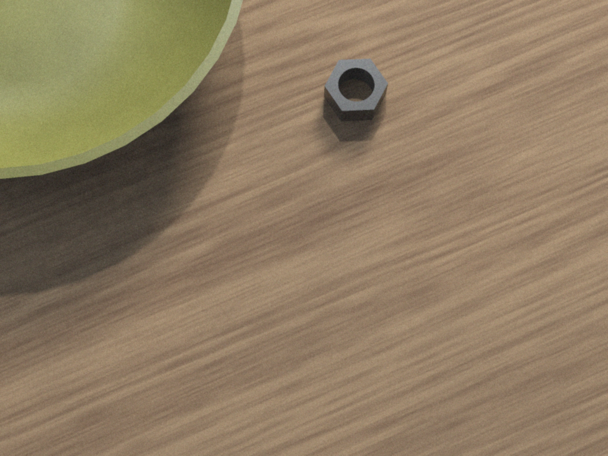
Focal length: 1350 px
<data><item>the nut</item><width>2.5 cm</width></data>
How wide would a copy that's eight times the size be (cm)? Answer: 20 cm
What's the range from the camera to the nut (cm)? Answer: roughly 54.8 cm
